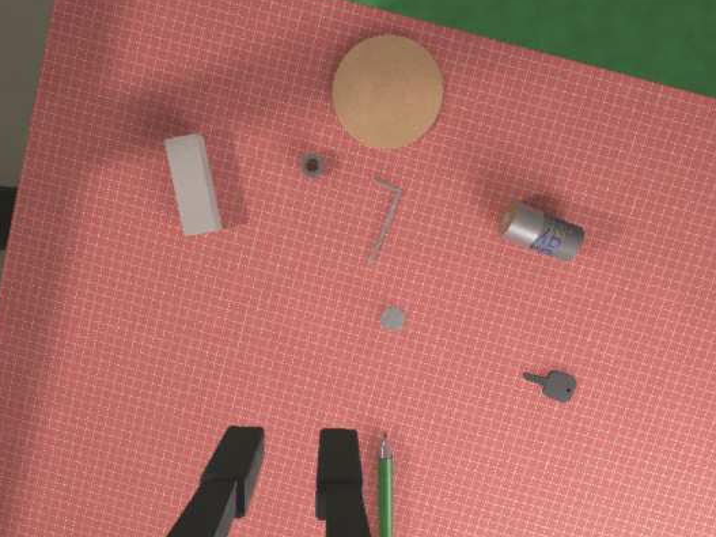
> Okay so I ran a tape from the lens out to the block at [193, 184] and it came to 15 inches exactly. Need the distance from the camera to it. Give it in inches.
15 inches
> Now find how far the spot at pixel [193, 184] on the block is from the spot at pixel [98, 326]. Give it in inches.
approx. 6.9 inches
